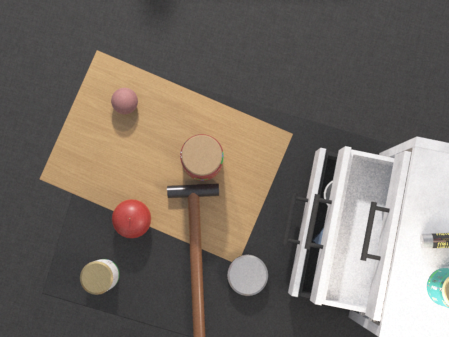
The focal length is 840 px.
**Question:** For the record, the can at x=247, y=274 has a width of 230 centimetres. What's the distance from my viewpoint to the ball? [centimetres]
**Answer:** The ball sits about 176 centimetres away.

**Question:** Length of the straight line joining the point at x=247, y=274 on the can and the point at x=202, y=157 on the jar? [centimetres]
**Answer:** roughly 28 centimetres

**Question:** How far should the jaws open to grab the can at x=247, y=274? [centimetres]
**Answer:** About 8 centimetres, going by the photo. Is 230 centimetres a typo?

